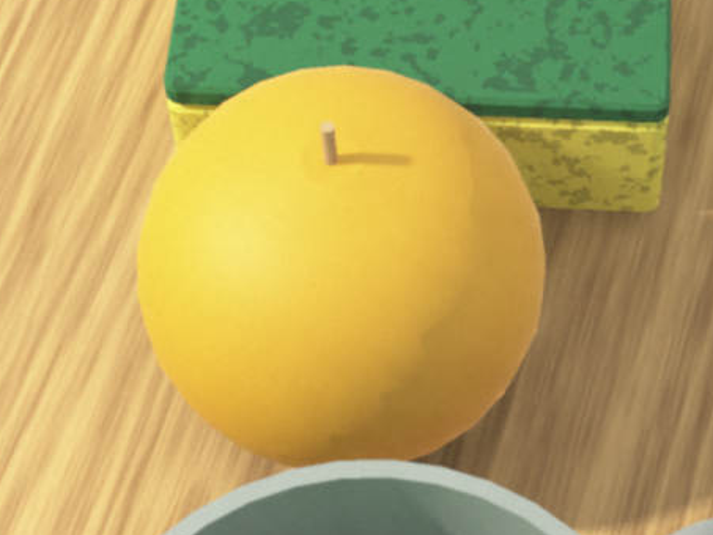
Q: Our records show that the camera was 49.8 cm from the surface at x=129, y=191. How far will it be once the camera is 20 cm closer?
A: 29.8 cm
